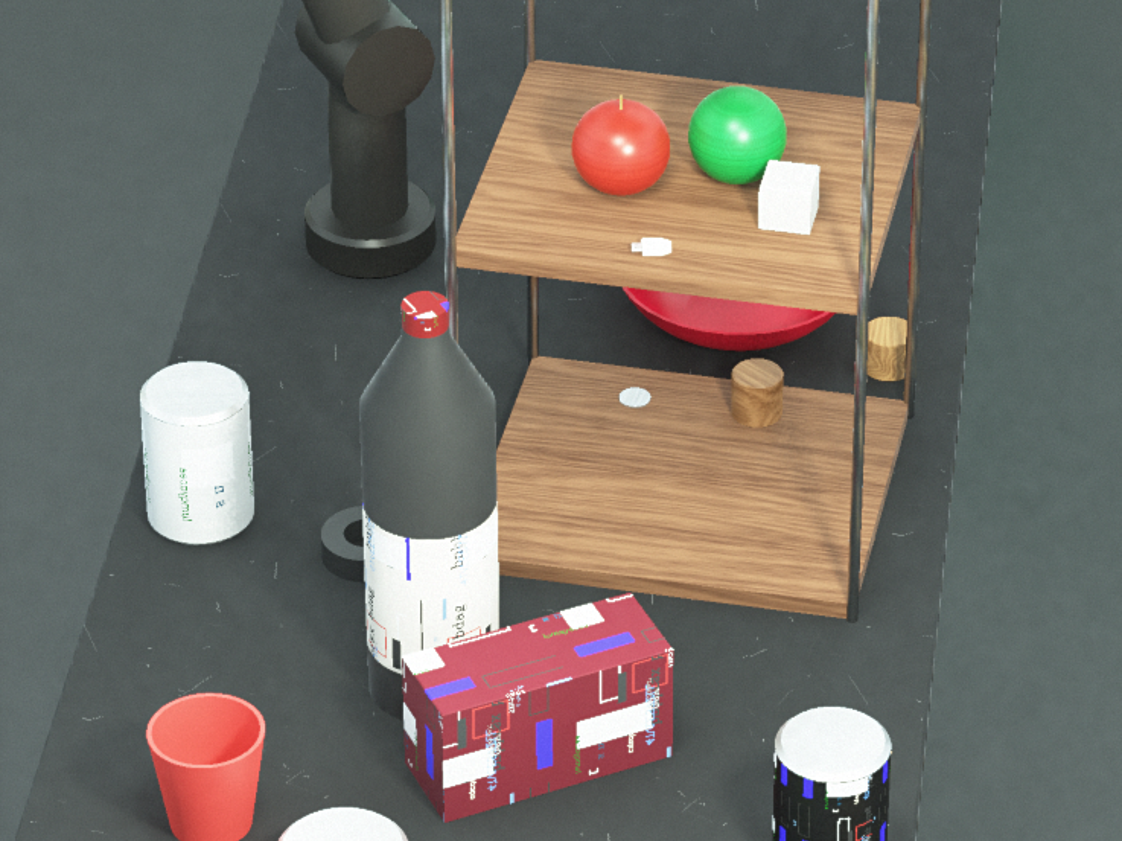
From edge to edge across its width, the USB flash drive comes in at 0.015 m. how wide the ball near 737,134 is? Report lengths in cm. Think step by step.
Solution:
Distance from the camera ≈ 348.1 cm
Edge pixels: (702, 169), (771, 100)
Size in the image = sqrt((771 - 702)^2 + (169 - 100)^2) = 98 px
Focal length ≈ 5180 px
Physical size = distance from the camera * size in the image / focal length = 348.1 * 98 / 5180 = 6.6 cm
